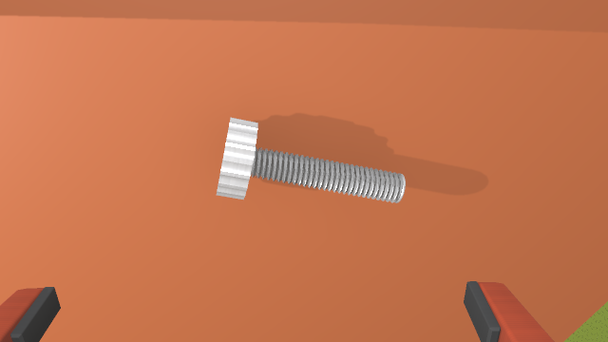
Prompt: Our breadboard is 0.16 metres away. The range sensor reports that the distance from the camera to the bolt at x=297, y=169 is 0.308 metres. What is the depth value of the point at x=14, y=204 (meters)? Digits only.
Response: 0.328

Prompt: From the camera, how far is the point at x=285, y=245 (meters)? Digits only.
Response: 0.36

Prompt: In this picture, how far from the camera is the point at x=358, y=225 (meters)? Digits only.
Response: 0.362

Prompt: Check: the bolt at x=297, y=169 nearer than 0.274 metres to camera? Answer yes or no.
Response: no

